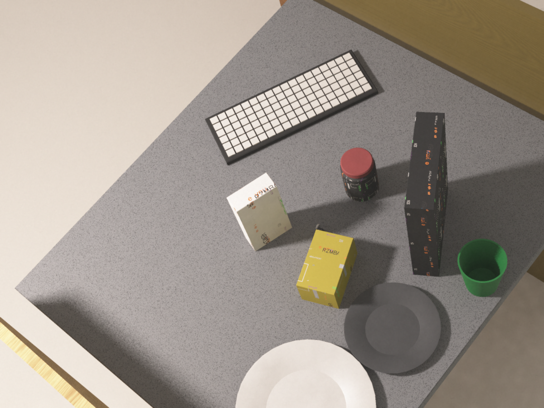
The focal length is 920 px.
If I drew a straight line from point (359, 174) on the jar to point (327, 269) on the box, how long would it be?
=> 0.19 metres.
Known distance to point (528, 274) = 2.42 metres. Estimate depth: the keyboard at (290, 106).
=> 1.87 metres.
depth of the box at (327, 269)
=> 1.62 metres.
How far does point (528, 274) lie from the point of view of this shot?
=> 2.42 metres.
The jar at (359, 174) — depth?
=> 1.66 metres.
